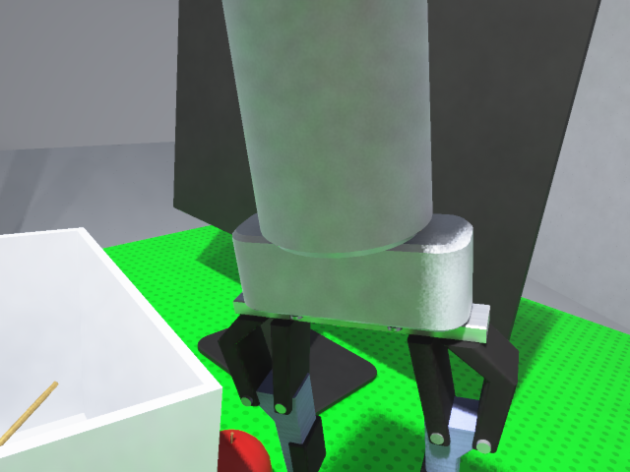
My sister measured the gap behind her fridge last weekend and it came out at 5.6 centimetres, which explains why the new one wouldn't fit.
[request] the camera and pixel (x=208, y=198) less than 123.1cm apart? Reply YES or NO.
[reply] YES.
